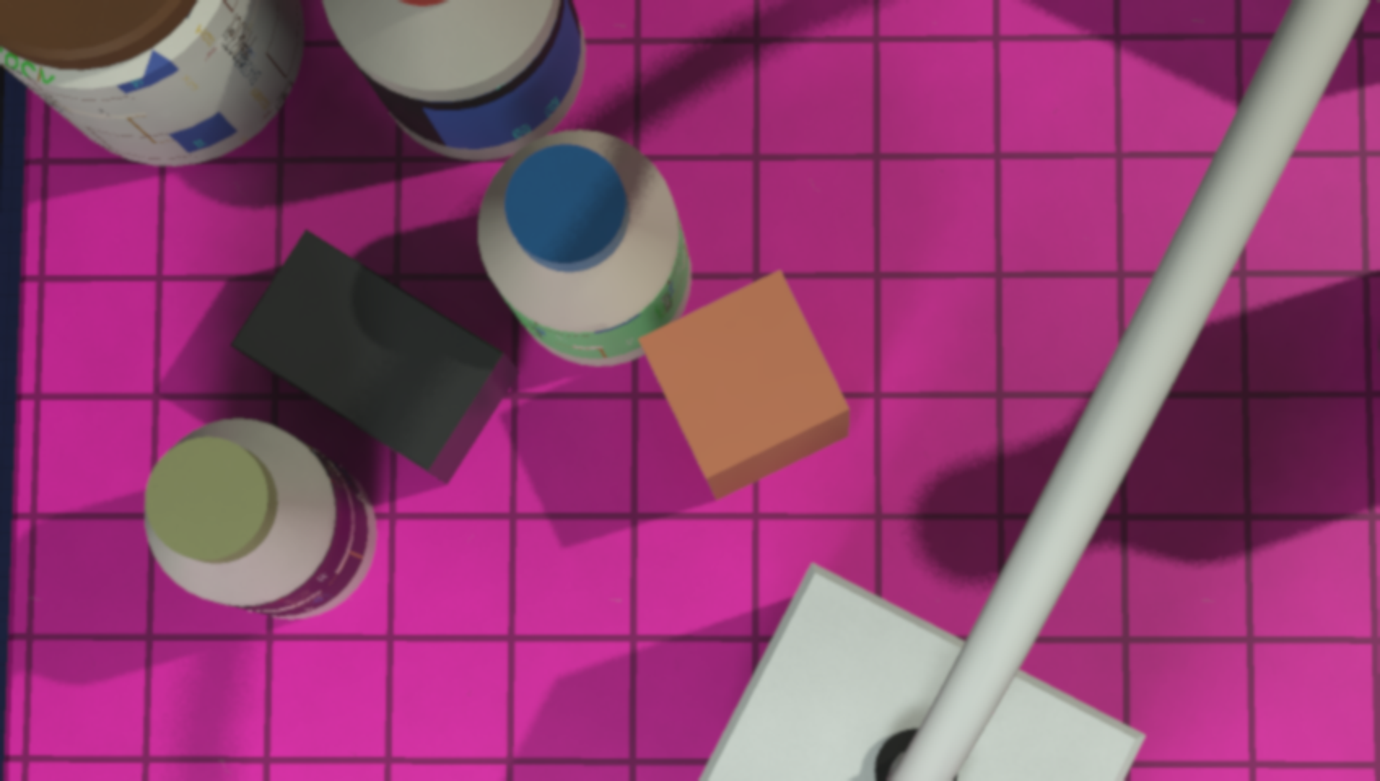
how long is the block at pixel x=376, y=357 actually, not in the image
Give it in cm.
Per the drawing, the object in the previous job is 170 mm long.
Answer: approx. 7.1 centimeters
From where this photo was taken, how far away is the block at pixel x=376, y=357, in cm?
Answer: approx. 78.8 centimeters
